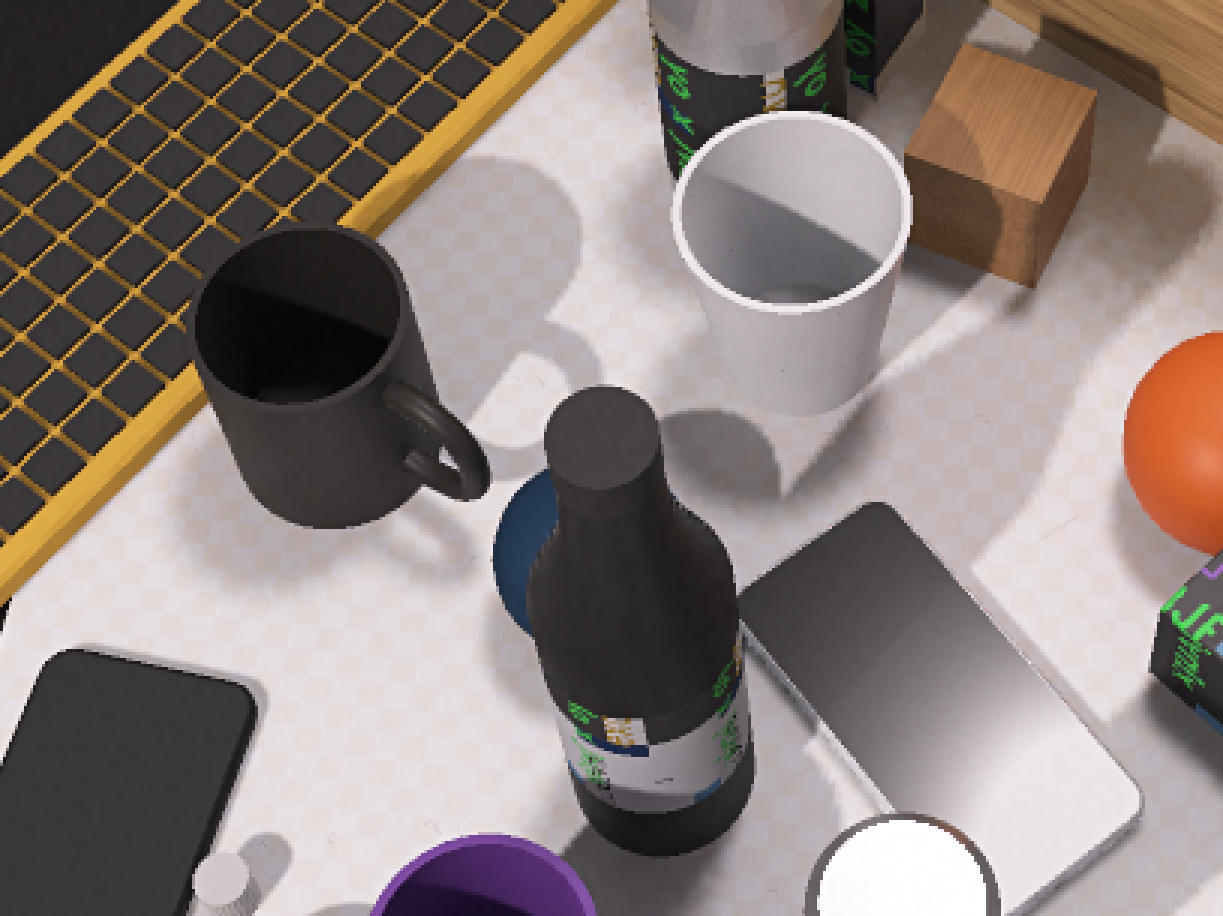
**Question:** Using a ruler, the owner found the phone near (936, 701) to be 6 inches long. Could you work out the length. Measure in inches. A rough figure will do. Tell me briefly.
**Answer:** 6 inches.

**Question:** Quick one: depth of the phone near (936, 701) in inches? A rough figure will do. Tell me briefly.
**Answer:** The depth is 38 inches.

